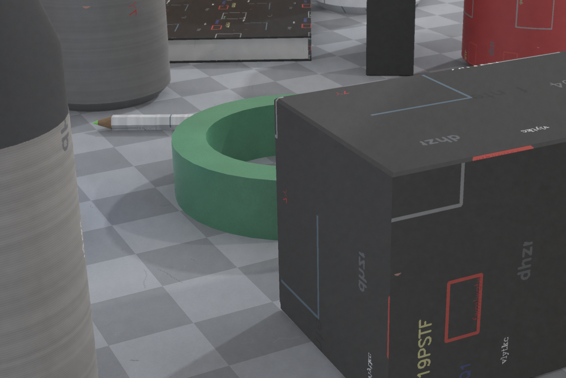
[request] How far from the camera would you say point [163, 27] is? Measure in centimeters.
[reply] 52.1 centimetres
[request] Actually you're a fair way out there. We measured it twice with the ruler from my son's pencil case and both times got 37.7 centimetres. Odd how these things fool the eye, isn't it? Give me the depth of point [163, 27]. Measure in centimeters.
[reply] 37.7 centimetres
